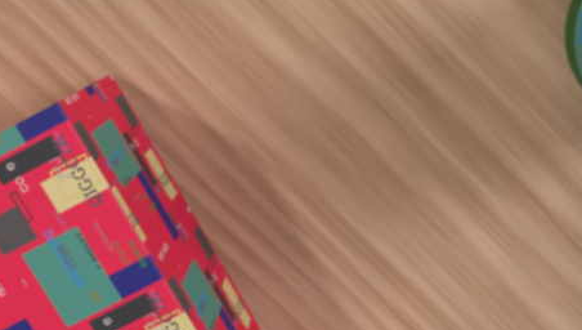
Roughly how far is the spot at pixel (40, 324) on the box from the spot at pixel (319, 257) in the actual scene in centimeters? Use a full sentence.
Going straight from the spot at pixel (40, 324) on the box to the spot at pixel (319, 257) covers 10.6cm.
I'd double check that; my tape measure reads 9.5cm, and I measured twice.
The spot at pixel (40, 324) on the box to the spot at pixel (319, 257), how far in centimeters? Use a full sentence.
The straight-line distance between the spot at pixel (40, 324) on the box and the spot at pixel (319, 257) is 9.5cm.
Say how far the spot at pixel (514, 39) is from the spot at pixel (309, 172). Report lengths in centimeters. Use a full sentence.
The direct distance between the spot at pixel (514, 39) and the spot at pixel (309, 172) works out to 7.8cm.
